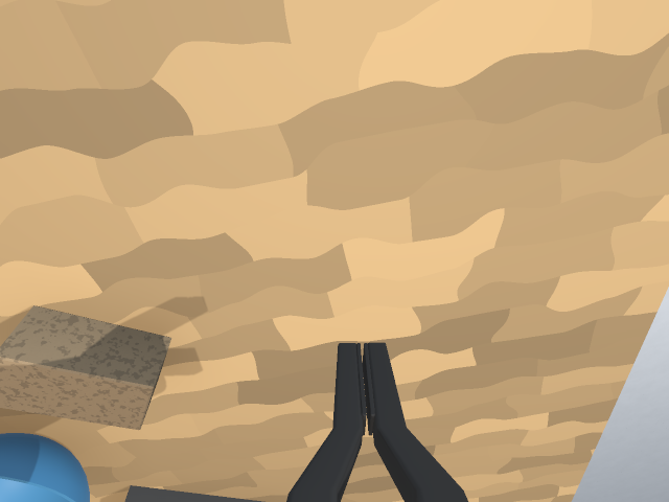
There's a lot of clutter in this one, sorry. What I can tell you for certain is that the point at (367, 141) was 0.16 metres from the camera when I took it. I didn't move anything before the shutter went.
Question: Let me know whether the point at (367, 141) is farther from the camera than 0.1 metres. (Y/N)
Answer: Y

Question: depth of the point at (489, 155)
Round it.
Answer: ~0.17 metres

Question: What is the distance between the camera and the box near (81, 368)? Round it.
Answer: ~0.18 metres

